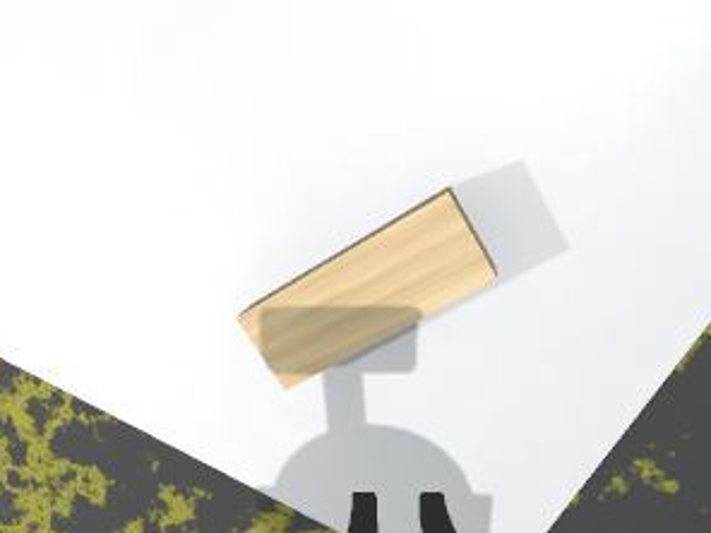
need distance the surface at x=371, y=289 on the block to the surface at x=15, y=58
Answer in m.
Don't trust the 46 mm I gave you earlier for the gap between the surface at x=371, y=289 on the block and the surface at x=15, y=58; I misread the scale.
0.192 meters or so.

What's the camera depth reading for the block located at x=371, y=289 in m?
Looks like 0.26 meters.

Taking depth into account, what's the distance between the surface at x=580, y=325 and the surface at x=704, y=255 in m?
approx 0.056 meters

